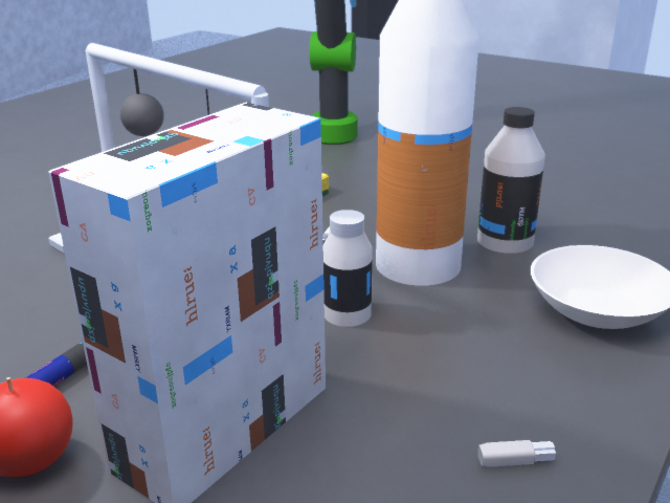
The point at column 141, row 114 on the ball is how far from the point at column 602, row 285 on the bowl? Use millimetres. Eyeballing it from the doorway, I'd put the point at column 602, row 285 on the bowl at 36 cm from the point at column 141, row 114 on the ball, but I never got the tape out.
Around 478 millimeters, point to point.
